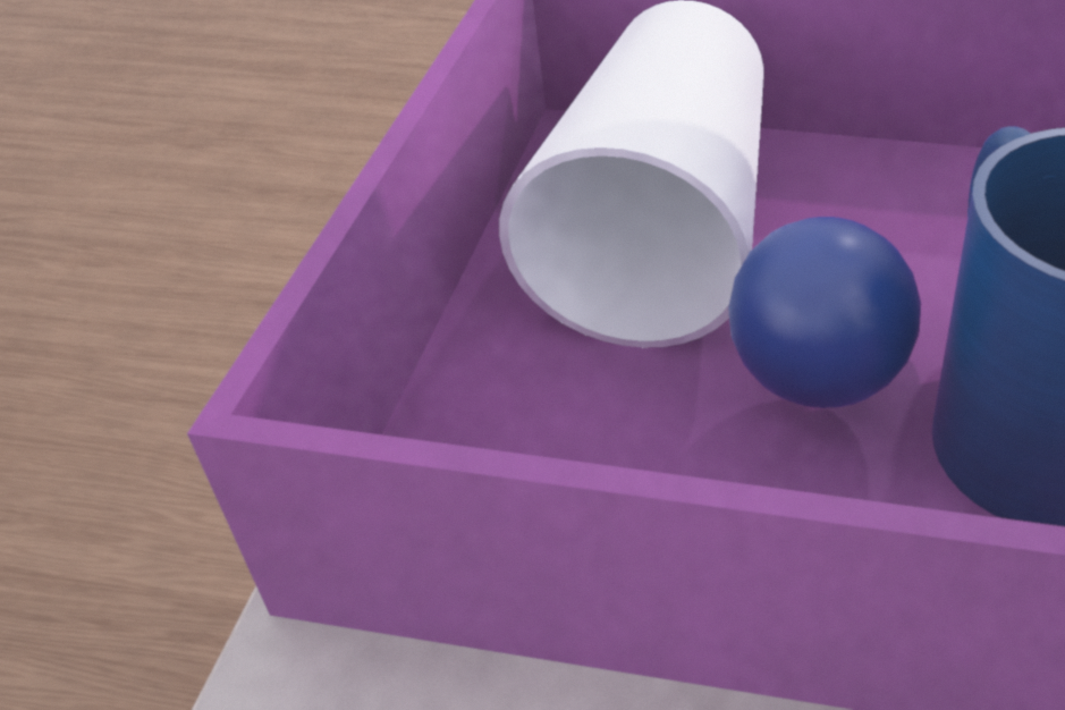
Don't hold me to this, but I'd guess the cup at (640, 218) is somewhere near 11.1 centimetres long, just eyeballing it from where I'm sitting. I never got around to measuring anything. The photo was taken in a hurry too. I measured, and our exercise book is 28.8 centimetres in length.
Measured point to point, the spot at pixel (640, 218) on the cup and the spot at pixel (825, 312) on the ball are 12.6 centimetres apart.
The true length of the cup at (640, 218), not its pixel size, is 12.8 centimetres.
